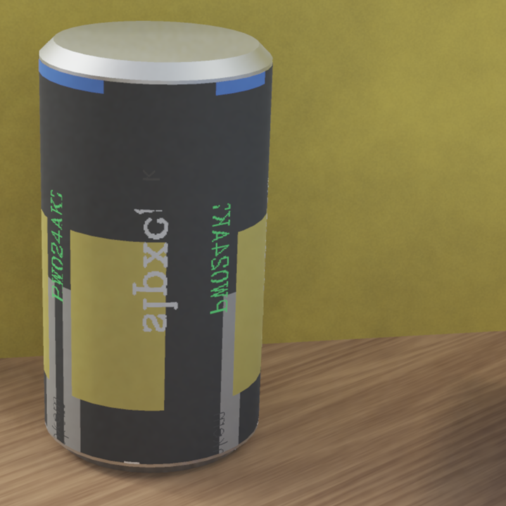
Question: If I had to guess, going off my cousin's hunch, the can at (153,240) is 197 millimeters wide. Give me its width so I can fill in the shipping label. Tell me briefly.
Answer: Around 64 millimeters across.

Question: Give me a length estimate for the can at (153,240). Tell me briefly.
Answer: Estimated 133 millimeters.

